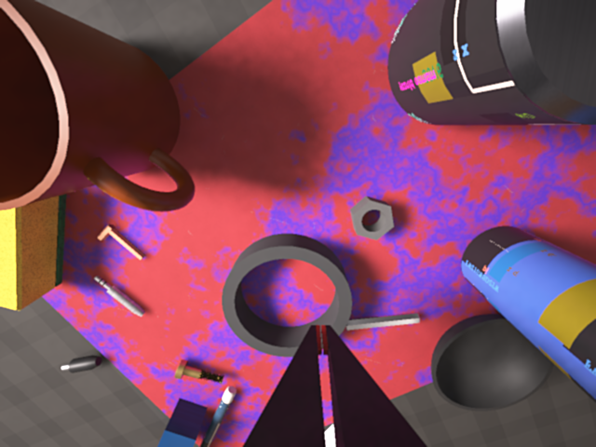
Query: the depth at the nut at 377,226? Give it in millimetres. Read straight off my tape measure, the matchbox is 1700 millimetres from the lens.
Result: 200 millimetres
